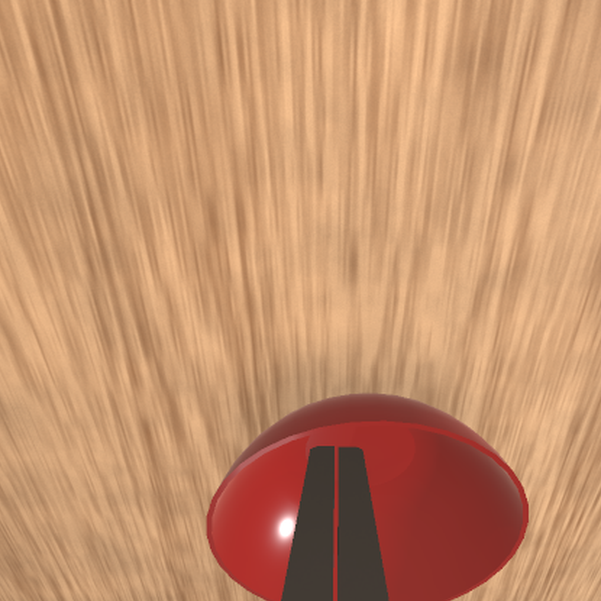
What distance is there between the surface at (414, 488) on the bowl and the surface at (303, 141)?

Roughly 243 mm

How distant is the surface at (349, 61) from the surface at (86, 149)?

Roughly 125 mm

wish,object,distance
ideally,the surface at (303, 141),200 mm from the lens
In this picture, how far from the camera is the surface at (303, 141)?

Roughly 216 mm

